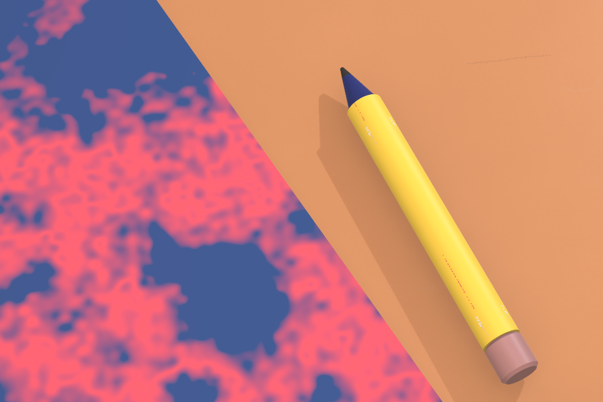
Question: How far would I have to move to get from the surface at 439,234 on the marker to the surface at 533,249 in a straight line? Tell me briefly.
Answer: Somewhere around 3.3 cm.

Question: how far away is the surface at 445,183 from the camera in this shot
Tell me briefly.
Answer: Roughly 40.6 cm from the viewpoint.

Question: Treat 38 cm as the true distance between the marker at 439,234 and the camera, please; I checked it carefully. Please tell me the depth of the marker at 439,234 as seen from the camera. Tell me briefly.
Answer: Depth: 38 cm.

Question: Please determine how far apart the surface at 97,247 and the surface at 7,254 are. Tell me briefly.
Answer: I get 2.8 cm.

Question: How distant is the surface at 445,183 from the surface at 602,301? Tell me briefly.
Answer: It comes to 6.1 cm.

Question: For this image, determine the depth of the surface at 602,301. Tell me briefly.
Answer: Depth: 38.2 cm.

